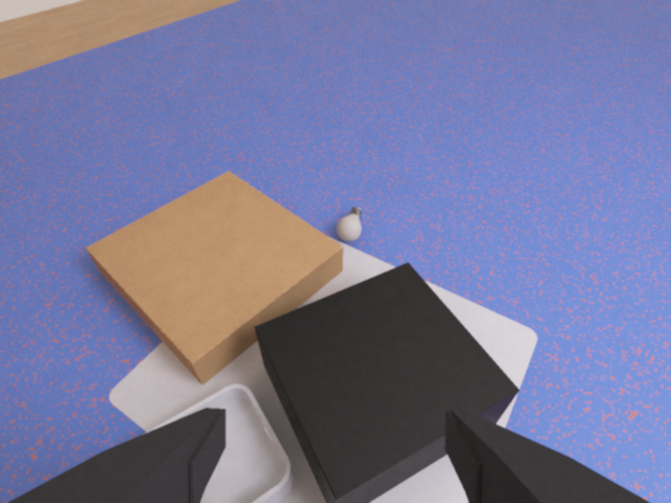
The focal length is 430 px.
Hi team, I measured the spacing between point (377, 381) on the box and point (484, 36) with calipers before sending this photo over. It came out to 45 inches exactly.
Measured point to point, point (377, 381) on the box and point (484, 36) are 45 inches apart.
